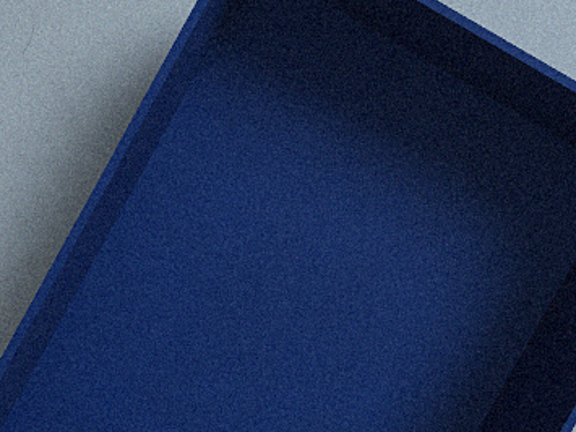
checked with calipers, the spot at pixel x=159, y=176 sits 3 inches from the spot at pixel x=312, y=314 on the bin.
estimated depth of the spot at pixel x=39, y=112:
11 inches
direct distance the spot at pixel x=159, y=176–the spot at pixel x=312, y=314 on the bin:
3 inches
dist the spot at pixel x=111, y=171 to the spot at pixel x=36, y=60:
3 inches
